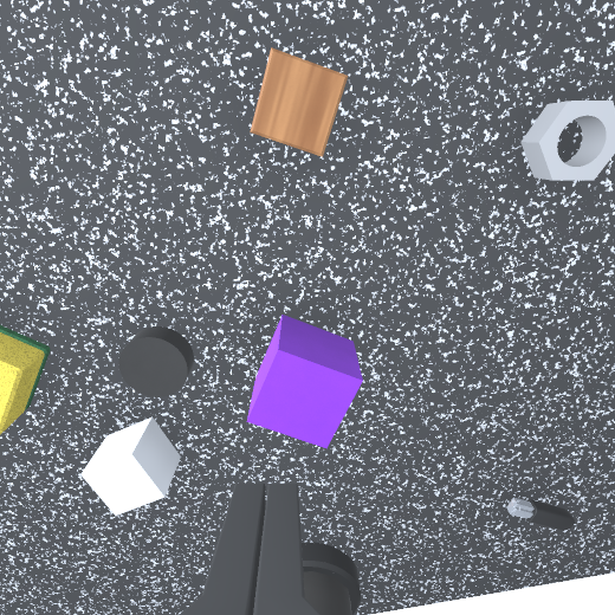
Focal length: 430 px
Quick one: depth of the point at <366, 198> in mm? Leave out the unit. 254
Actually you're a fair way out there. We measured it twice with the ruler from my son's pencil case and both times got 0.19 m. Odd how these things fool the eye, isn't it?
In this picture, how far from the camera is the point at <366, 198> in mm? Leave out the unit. 190
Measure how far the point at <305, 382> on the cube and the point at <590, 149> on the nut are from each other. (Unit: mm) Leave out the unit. 151
